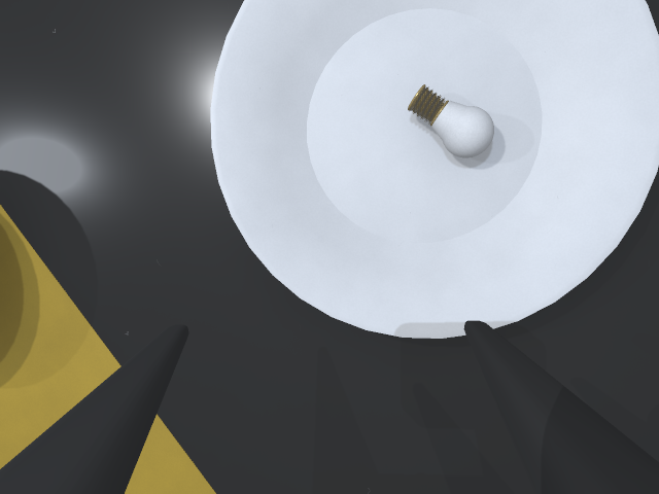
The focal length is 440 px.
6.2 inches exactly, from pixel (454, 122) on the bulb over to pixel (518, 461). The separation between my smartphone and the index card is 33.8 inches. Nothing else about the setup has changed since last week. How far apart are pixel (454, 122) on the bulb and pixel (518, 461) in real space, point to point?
6.2 inches.
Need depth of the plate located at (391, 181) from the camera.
7.9 inches.
